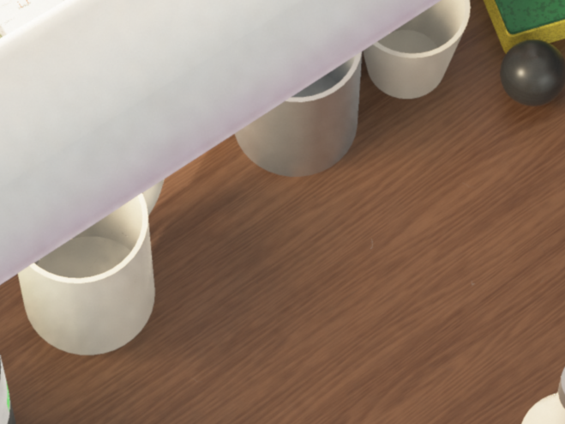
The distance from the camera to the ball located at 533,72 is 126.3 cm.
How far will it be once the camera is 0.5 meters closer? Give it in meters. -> 0.763
